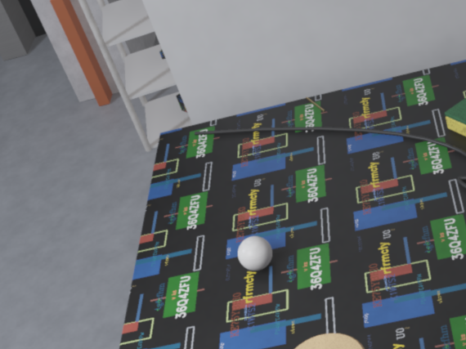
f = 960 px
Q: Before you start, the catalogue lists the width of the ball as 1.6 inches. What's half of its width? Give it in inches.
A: That comes to 0.8 inches.
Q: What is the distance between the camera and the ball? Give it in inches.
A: 45.5 inches.
